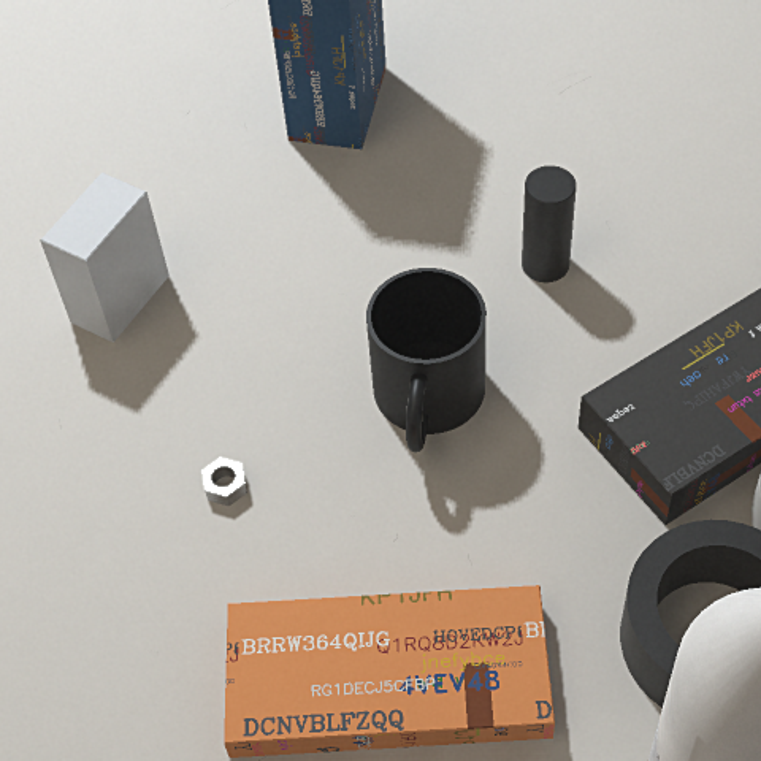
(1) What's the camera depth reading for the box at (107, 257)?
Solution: 977 millimetres
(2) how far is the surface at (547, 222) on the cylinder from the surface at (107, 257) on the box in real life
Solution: 294 millimetres
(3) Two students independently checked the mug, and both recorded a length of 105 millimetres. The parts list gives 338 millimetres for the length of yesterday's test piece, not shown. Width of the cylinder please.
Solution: 30 millimetres
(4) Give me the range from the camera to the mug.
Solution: 944 millimetres
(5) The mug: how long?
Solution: 105 millimetres
